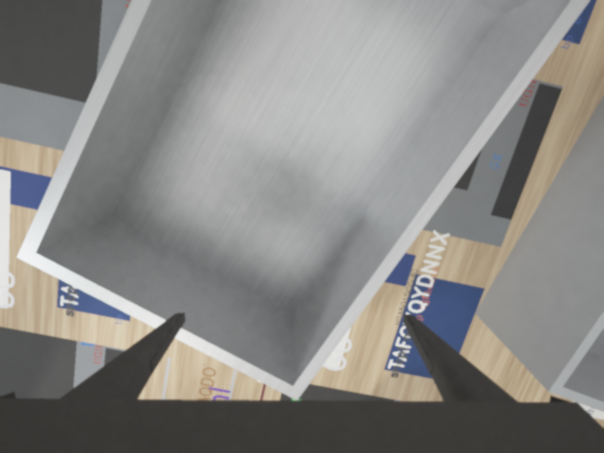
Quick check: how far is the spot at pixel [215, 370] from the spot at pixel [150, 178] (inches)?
6.3 inches
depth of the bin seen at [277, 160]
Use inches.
10 inches
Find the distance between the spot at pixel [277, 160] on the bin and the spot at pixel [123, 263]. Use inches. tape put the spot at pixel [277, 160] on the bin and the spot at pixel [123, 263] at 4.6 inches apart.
4.6 inches
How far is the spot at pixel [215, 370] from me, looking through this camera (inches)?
11.8 inches
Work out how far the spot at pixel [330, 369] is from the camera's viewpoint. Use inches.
11.8 inches
